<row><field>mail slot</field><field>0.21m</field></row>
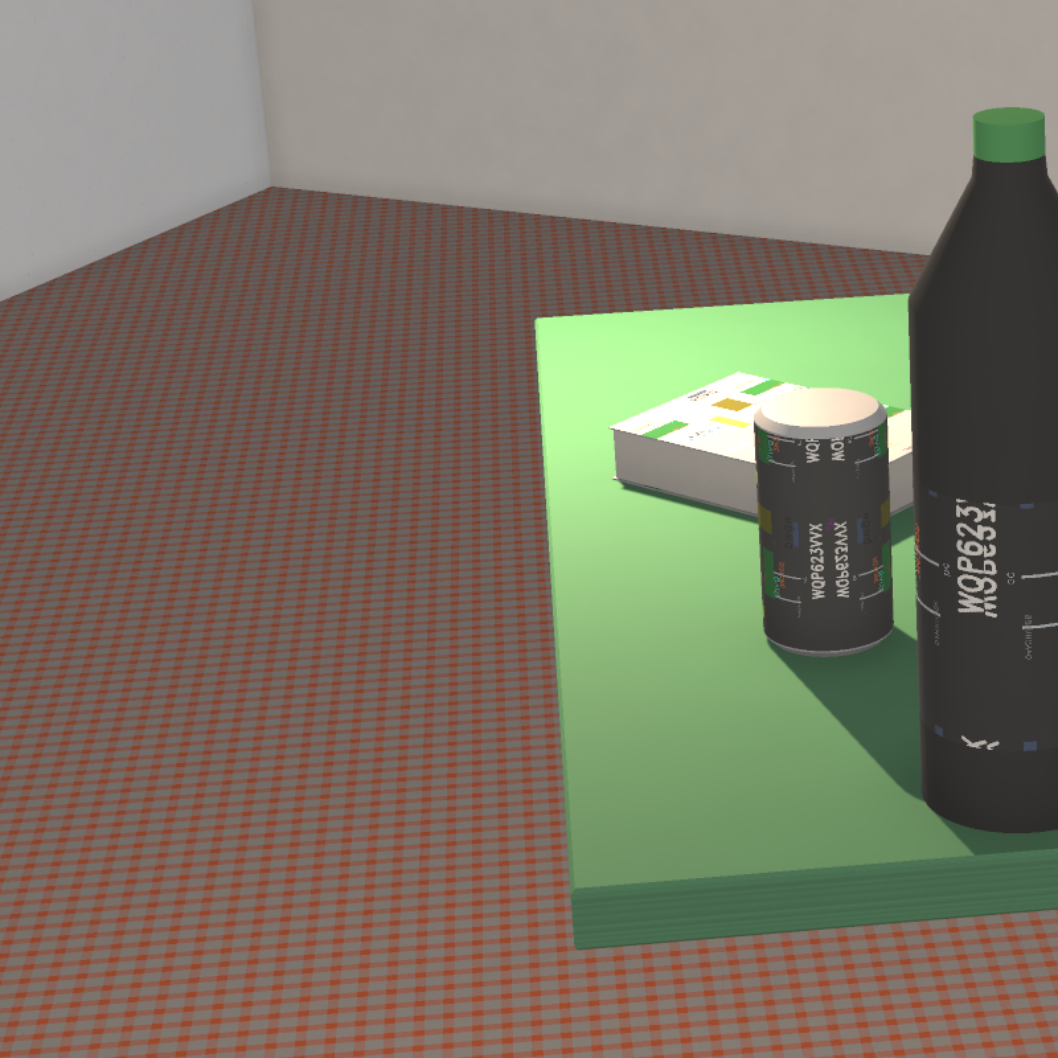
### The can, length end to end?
0.13m.

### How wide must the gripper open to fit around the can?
0.06m.

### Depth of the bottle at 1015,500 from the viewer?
1.3m.

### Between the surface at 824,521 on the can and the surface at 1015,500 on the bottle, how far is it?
0.23m.

